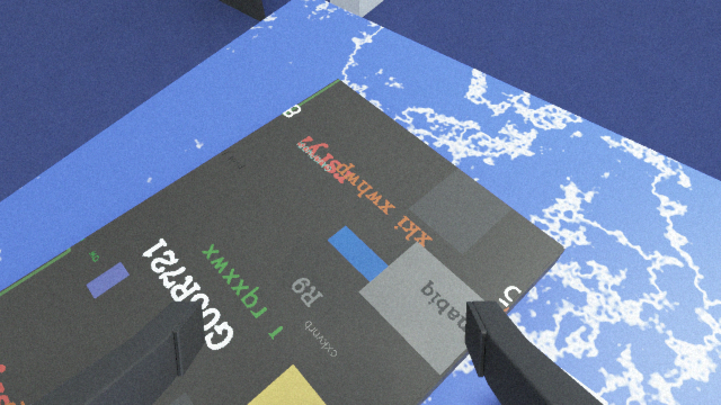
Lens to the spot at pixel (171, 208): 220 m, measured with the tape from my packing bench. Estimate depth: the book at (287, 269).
Roughly 199 millimeters.
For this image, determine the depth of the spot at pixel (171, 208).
220 m can't be right. It looks like about 219 millimeters.
